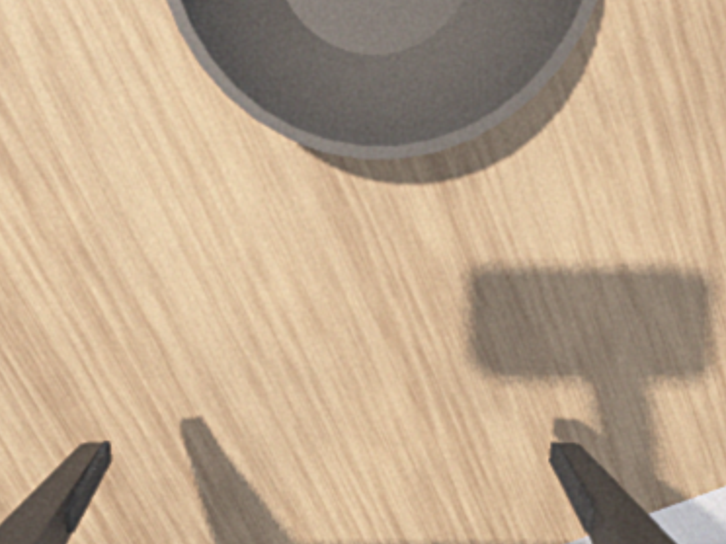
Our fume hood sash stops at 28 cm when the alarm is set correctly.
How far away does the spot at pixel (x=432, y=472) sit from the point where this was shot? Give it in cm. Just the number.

23.6

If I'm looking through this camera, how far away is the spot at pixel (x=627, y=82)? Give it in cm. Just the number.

20.1

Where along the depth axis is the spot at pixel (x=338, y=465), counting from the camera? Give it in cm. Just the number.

23.4

